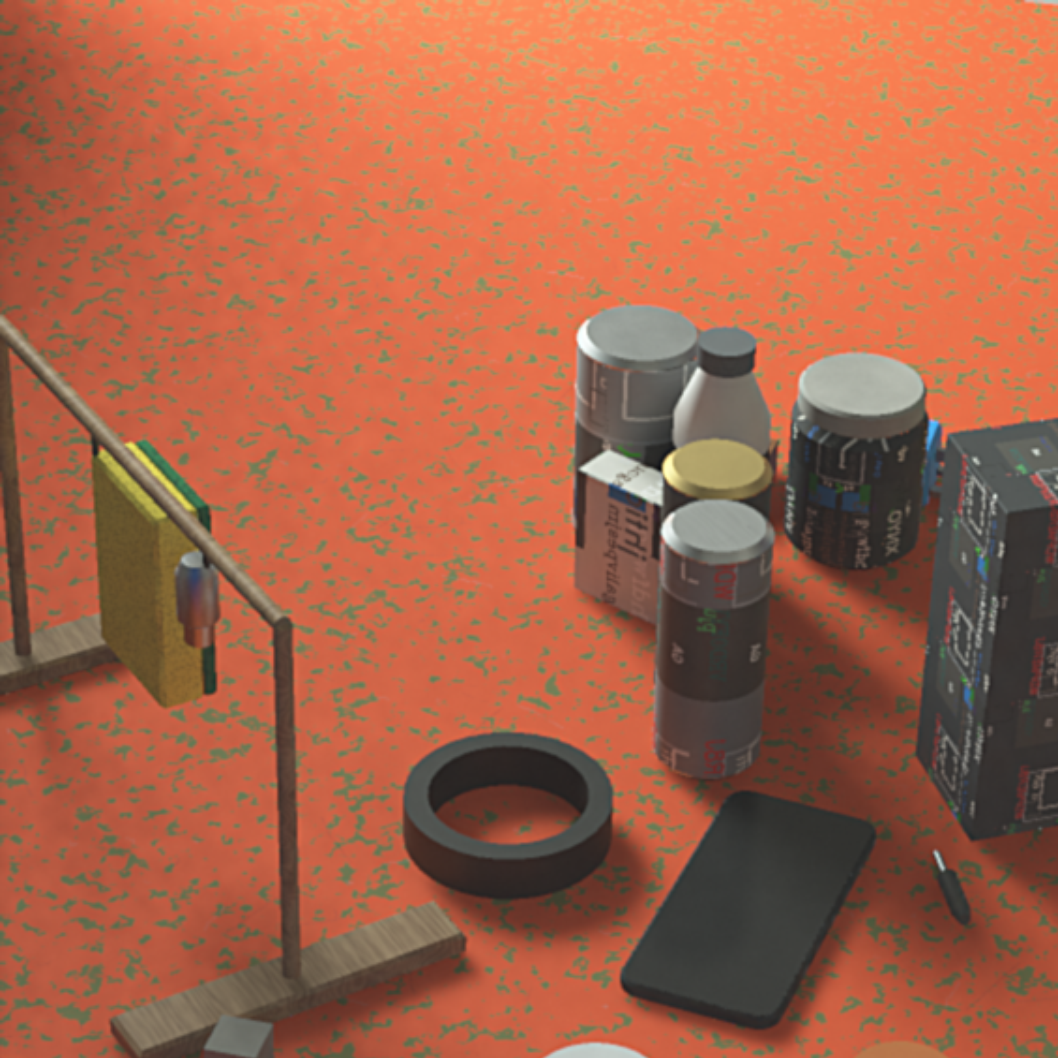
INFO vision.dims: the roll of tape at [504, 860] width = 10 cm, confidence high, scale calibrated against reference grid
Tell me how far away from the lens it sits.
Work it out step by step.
True size = 10.0 cm (from the question)
Edge pixels: (403, 815), (611, 815)
Size in the image = 611 - 403 = 208 px
Focal length: about 3510 px
Depth = focal length * true size / size in the image = 3510 * 10.0 / 208 = 168.8 cm
